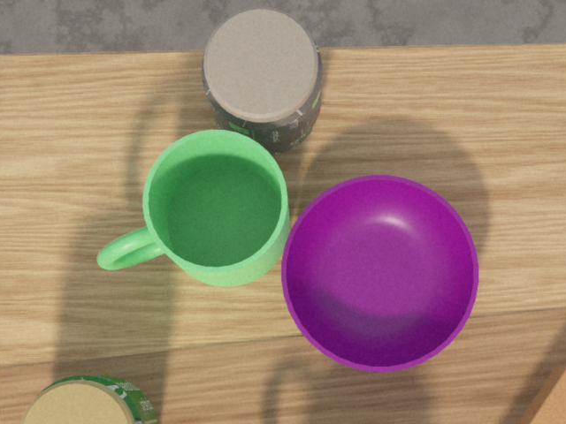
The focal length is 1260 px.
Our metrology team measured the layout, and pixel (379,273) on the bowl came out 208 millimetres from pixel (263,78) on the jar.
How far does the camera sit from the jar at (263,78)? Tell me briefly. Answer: The depth is 914 millimetres.
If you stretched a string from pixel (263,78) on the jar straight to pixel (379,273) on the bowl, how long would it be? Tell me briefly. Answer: Based on your figure, 208 millimetres.
